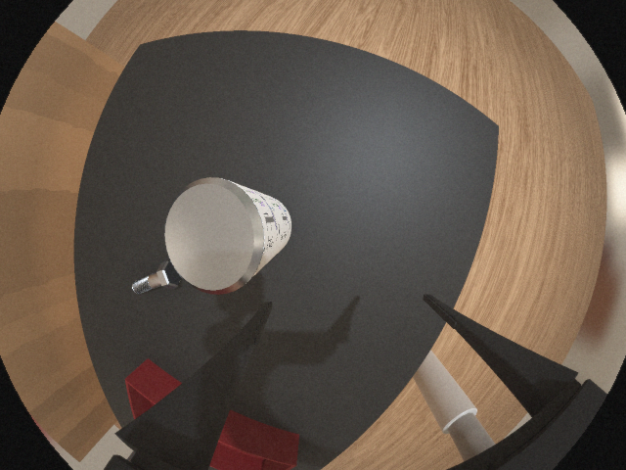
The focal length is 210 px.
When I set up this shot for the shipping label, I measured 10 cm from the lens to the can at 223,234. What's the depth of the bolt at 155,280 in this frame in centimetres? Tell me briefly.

It's 20.6 cm away.

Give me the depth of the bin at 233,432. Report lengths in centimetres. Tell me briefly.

It's 21 cm away.

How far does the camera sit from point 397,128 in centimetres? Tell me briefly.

The depth is 20.7 cm.

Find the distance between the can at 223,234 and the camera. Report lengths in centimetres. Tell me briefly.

It's 10 cm.

